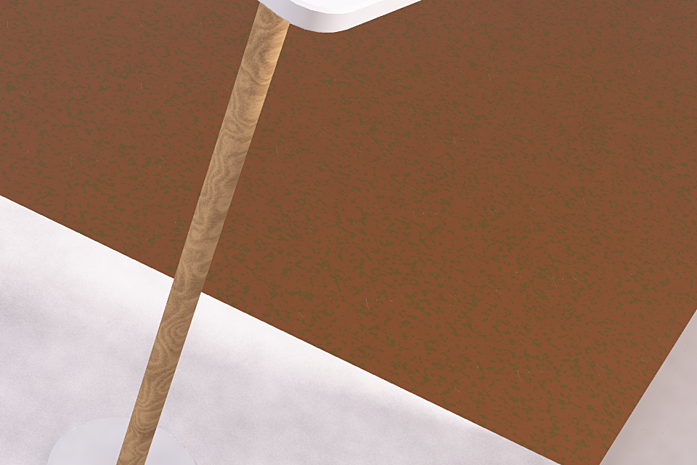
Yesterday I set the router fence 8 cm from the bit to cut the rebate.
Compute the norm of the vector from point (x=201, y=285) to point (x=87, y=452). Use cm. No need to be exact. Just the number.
12

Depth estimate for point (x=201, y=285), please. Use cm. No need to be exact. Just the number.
54

